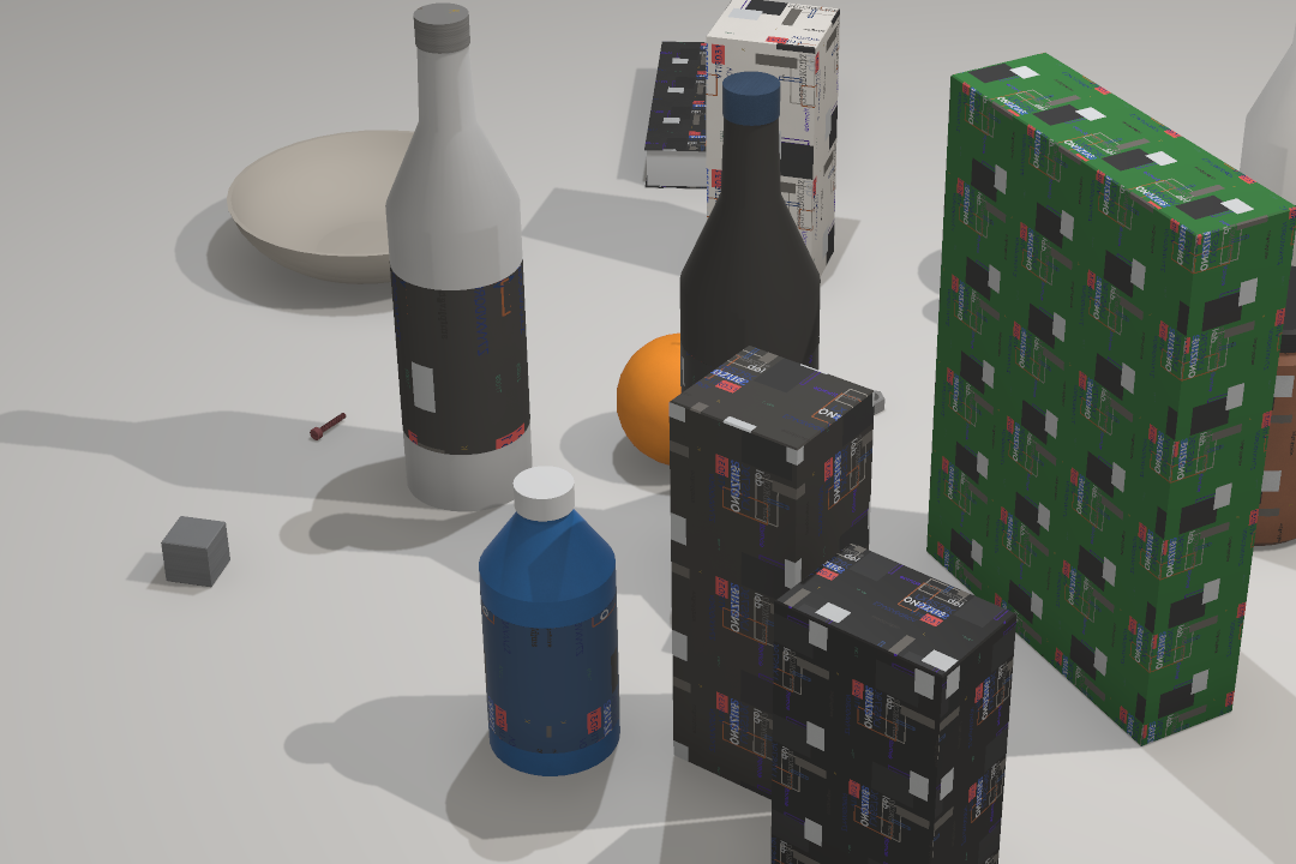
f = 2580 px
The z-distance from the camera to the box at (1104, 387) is 4 ft.
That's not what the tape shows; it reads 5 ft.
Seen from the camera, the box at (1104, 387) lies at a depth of 5 ft.
